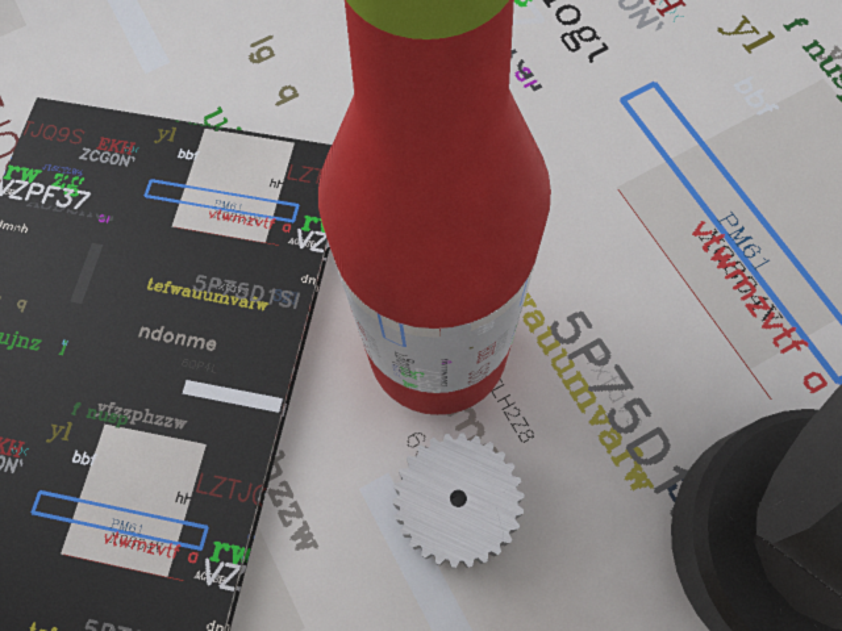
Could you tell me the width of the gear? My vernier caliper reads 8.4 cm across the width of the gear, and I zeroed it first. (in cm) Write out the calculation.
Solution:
True span ≈ 8.4 cm, as given
No estimate is needed, so the answer is 8.4 cm.
